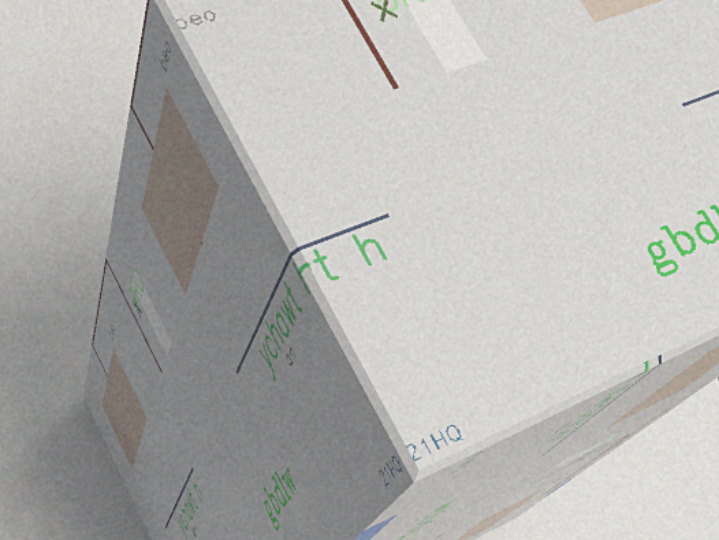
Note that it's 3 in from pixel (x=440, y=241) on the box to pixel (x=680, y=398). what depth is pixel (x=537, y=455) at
6.4 in
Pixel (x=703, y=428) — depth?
11.5 in
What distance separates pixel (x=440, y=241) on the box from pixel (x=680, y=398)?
3 in
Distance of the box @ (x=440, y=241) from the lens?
5.3 in
